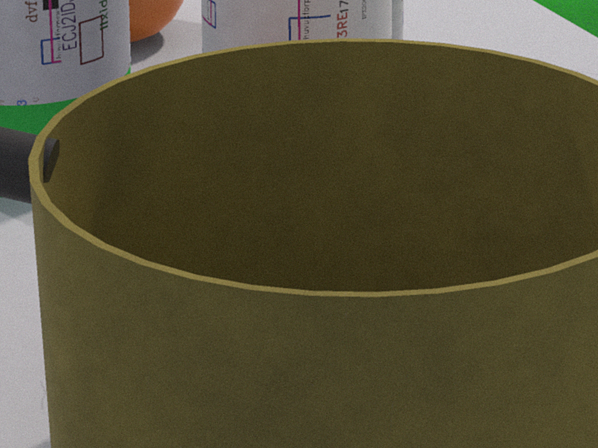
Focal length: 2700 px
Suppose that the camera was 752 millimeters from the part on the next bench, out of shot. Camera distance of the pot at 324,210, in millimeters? Roughly 937 millimeters.
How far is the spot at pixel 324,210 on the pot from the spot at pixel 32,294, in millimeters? Roughly 128 millimeters.
